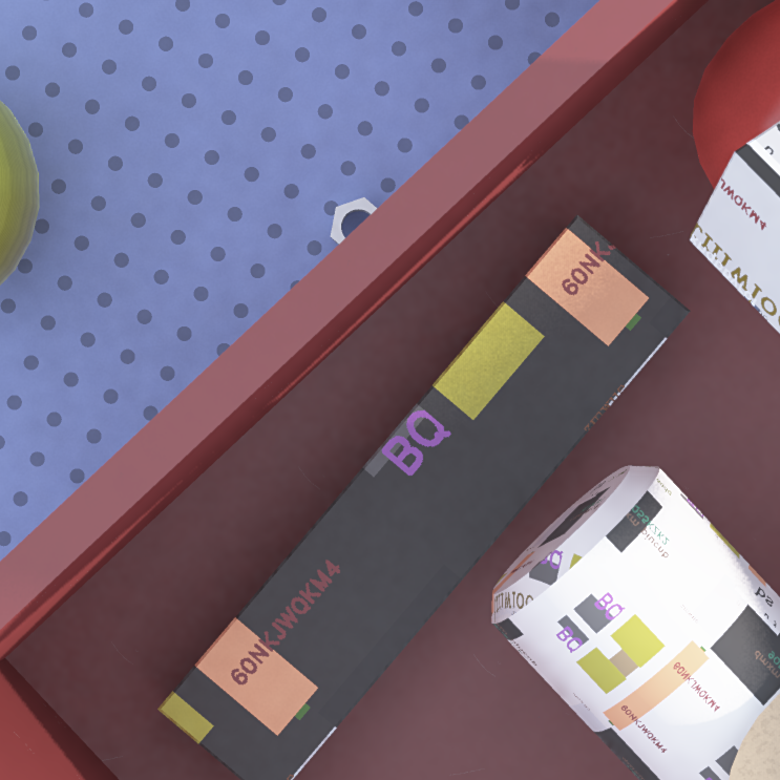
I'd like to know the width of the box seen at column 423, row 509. 1.7 in.
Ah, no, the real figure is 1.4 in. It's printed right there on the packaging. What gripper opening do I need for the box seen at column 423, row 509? 1.4 in.
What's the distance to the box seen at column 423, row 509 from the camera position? 29.1 in.
